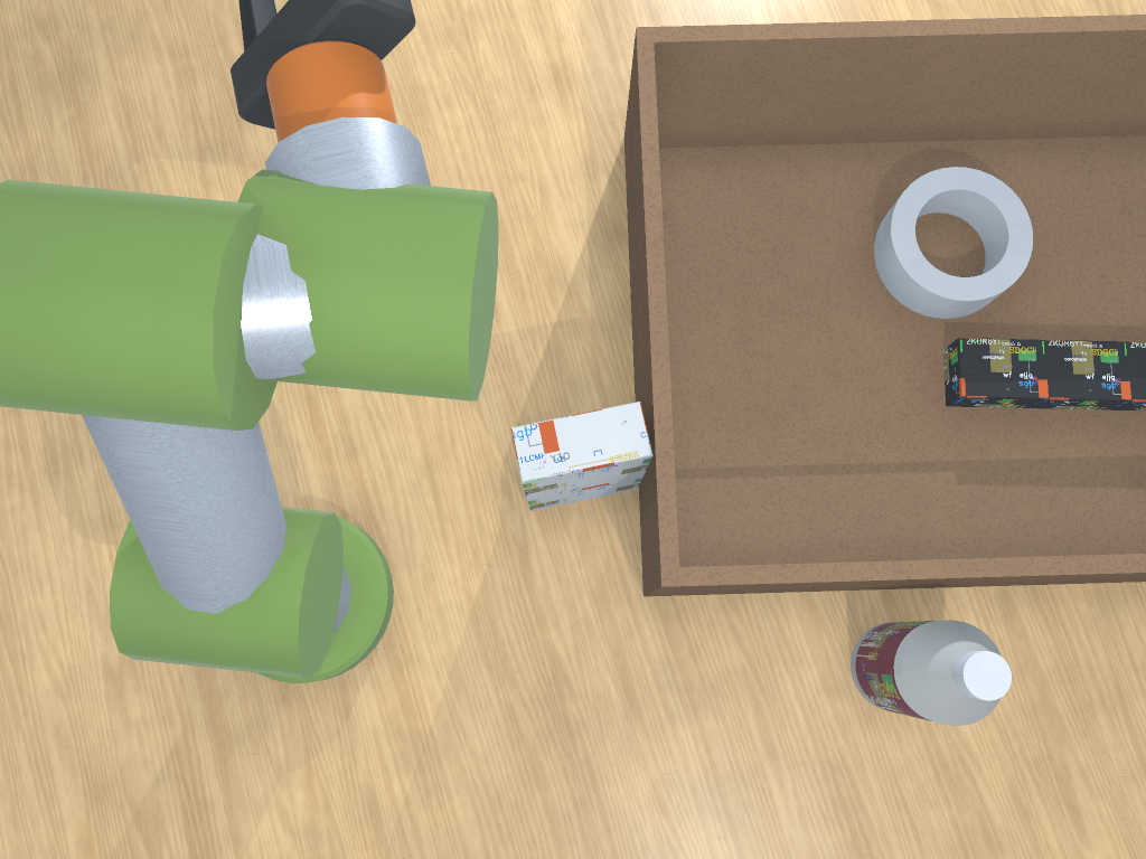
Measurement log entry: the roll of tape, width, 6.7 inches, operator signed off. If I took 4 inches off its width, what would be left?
2.7 inches

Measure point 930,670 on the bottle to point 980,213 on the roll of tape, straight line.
21.5 inches

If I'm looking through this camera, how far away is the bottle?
36.1 inches

